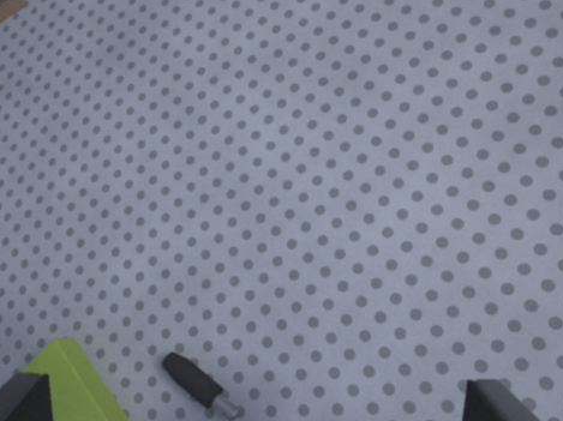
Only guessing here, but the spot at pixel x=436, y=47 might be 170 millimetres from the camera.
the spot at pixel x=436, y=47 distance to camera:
204 millimetres.
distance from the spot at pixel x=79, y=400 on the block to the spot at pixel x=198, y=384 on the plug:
51 millimetres.
